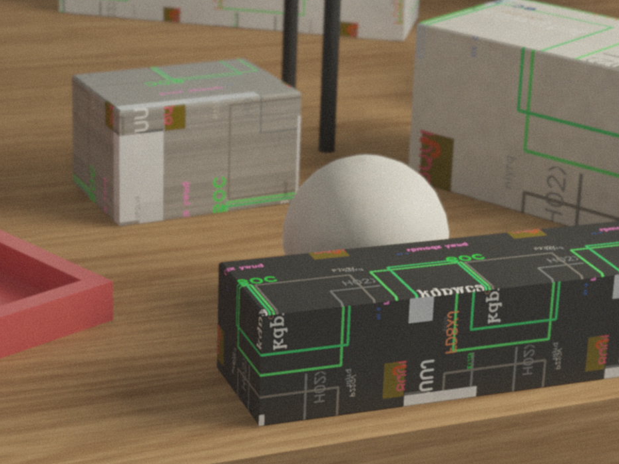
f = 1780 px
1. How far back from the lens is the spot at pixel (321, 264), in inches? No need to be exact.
Approximately 22 in.
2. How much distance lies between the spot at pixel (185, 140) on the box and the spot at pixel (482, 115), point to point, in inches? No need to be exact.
Approximately 5 in.
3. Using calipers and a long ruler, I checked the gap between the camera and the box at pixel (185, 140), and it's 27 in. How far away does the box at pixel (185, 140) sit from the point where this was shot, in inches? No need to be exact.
27 in.
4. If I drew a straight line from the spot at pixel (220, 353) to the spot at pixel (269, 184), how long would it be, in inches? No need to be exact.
It comes to 6 in.
